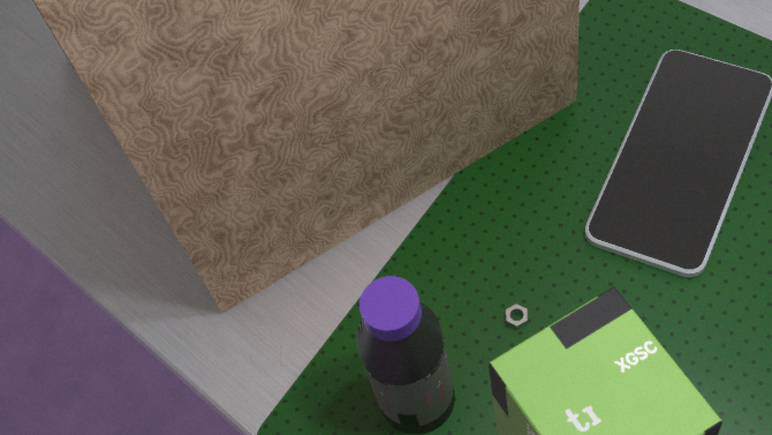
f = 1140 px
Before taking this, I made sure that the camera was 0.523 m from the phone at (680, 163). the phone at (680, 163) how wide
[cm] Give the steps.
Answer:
Depth = 52.3 cm (from the question)
Edges: (624, 138), (737, 182)
Span in the image = sqrt((737 - 624)**2 + (182 - 138)**2) = 121 px
Real span = depth * span in the image / focal length = 52.3 * 121 / 1140 = 5.6 cm
